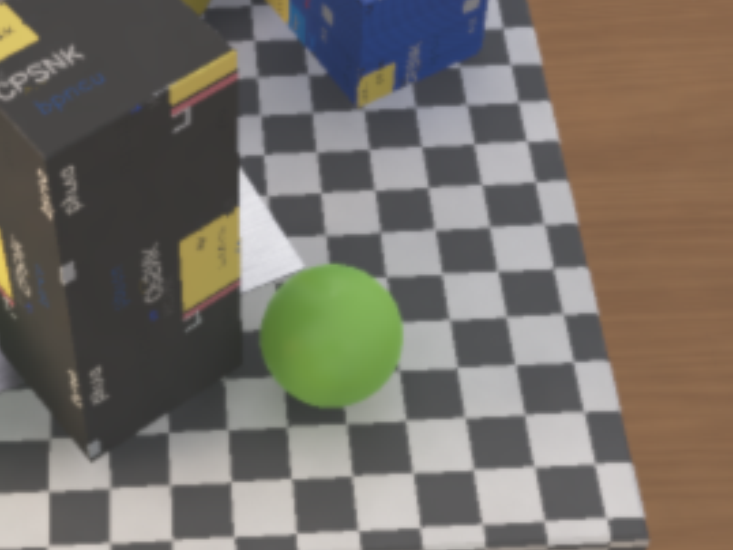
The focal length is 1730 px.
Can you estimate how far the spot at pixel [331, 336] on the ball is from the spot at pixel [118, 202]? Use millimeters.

~123 millimeters

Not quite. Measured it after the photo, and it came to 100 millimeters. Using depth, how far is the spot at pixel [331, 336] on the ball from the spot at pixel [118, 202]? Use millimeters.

100 millimeters

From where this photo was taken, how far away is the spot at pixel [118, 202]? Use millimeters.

~468 millimeters

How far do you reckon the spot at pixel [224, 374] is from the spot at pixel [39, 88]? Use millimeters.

~159 millimeters

